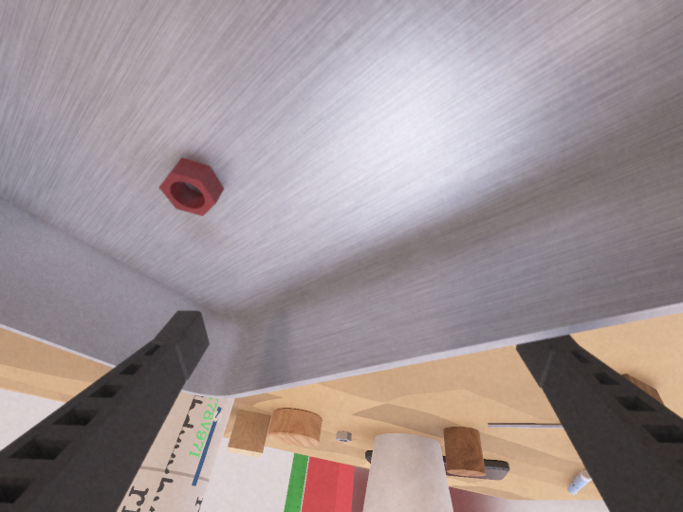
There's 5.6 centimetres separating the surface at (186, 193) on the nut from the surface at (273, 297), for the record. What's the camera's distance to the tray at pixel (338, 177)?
8.3 centimetres.
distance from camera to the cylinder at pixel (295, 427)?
25.5 centimetres from the camera.
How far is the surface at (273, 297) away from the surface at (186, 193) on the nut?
5.6 centimetres
